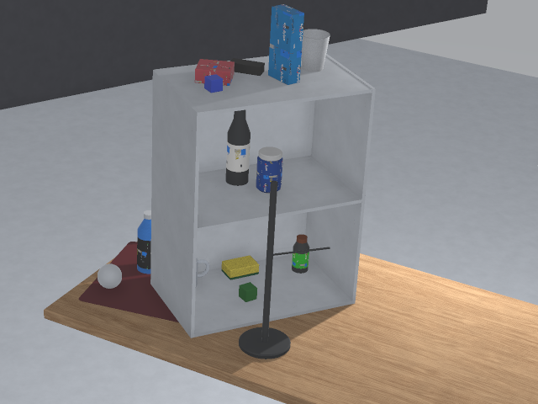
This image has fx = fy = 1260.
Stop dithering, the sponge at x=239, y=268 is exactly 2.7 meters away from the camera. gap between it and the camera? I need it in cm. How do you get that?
Distance = 270.0 cm (from the question)
So the depth is 270.0 cm.
